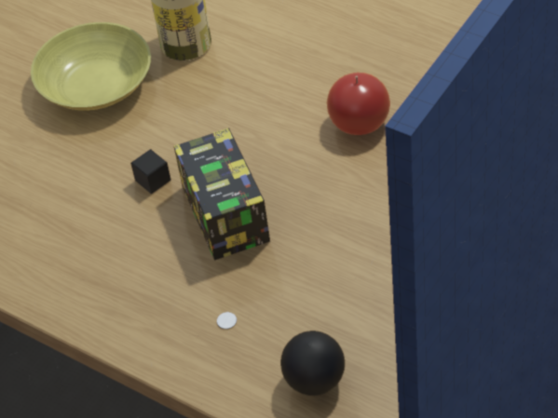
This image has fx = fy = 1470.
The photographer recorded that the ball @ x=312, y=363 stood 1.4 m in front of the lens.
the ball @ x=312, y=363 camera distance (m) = 1.4
